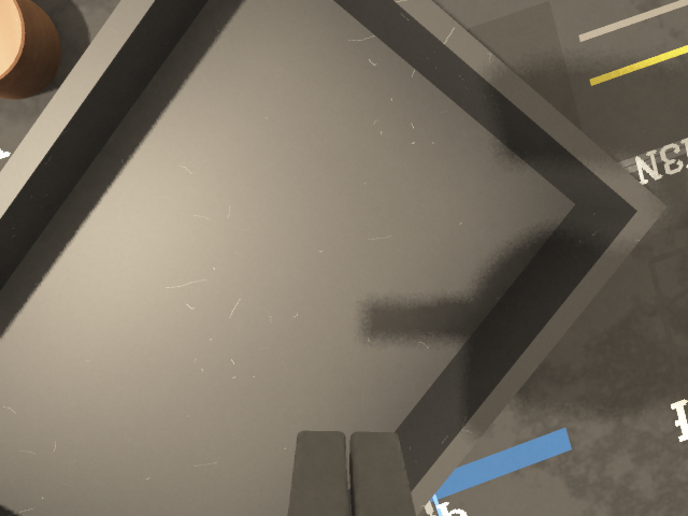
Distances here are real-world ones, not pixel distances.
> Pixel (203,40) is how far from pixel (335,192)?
approximately 75 millimetres
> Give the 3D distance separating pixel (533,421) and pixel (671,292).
approximately 83 millimetres
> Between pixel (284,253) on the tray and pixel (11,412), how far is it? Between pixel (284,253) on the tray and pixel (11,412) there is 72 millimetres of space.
72 millimetres
